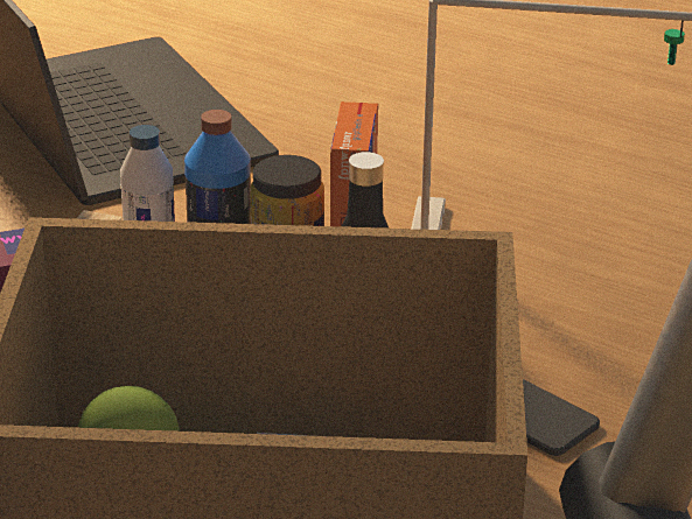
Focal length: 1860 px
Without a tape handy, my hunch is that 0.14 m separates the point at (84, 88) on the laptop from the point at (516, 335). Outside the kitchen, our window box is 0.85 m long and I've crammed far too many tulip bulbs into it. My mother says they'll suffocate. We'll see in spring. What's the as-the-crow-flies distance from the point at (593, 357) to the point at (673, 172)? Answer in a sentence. The segment joining the point at (593, 357) and the point at (673, 172) has a length of 0.39 m.
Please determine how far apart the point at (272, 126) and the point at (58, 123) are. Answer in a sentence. Measured point to point, the point at (272, 126) and the point at (58, 123) are 0.31 m apart.
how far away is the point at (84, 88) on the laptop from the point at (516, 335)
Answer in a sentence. Taking depth into account, the point at (84, 88) on the laptop and the point at (516, 335) are 0.96 m apart.
